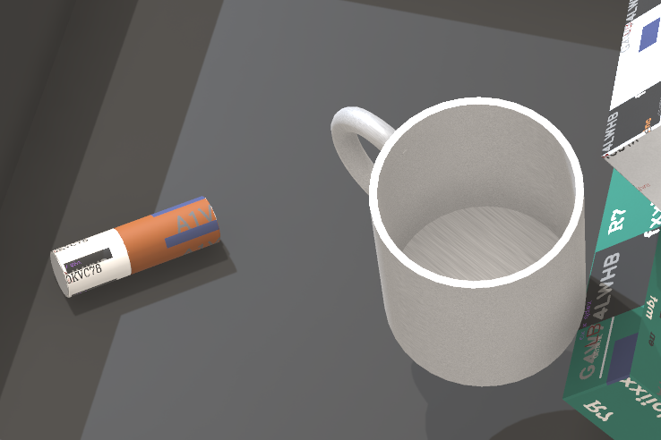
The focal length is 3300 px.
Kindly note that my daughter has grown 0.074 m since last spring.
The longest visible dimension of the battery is 0.07 m.
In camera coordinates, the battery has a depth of 1.39 m.
